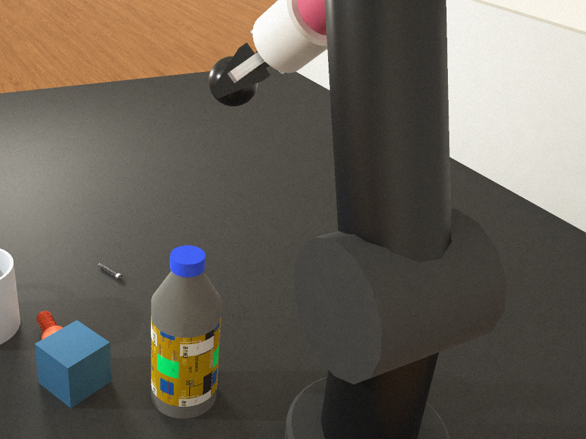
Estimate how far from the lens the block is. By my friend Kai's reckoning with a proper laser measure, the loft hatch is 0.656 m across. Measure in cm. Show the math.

True size ≈ 7.8 cm
Edges: (40, 384), (106, 340)
Size in pixels = √((106 − 40)² + (384 − 340)²) = 79 px
Focal length ≈ 680 px
Distance = focal length × true size ÷ size in pixels = 680 × 7.8 ÷ 79 = 67.1 cm
